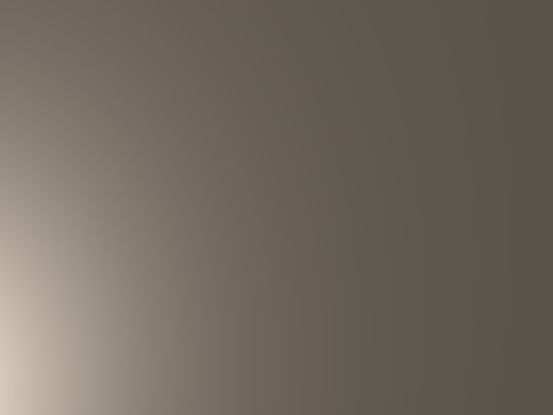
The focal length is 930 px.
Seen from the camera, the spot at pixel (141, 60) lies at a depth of 62 mm.
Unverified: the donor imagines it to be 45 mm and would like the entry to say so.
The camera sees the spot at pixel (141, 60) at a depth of 62 mm.
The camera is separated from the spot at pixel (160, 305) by 71 mm.
